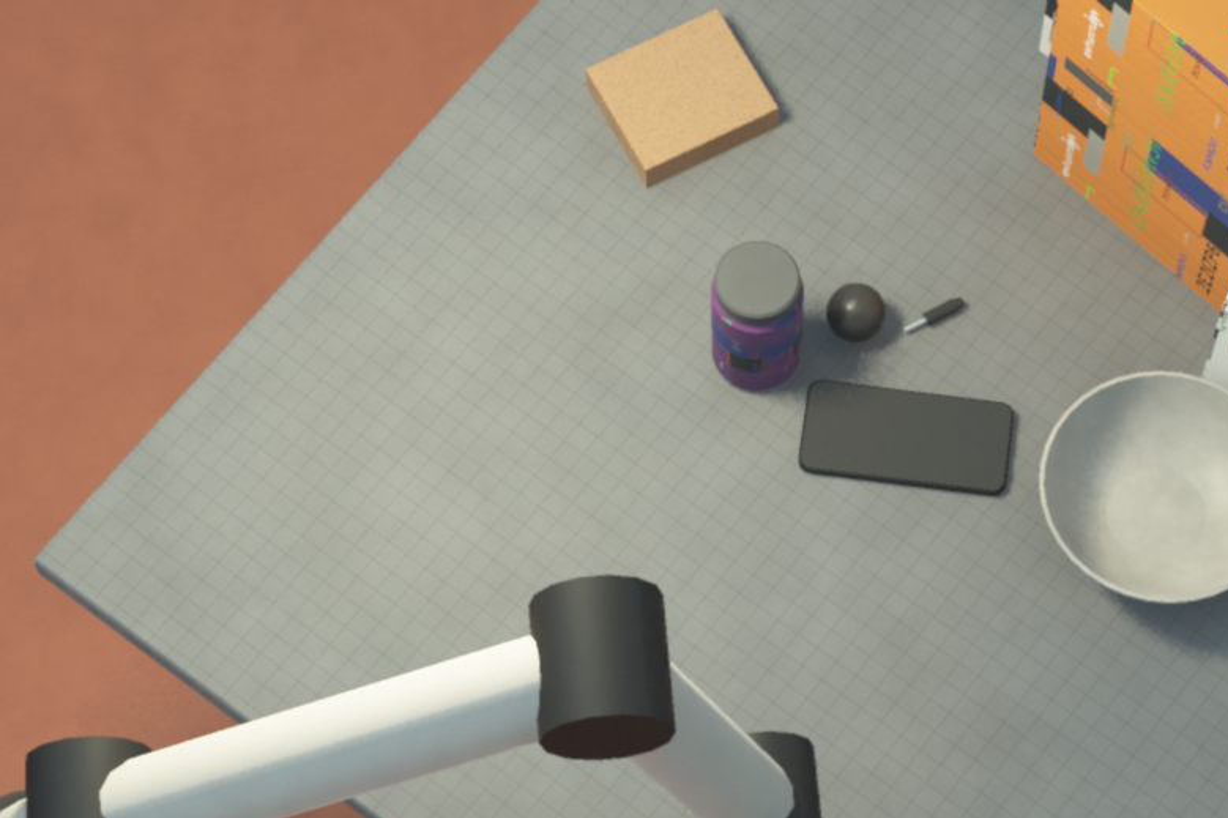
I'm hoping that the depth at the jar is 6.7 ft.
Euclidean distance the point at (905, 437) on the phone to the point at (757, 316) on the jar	0.5 ft.
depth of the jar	7.7 ft.
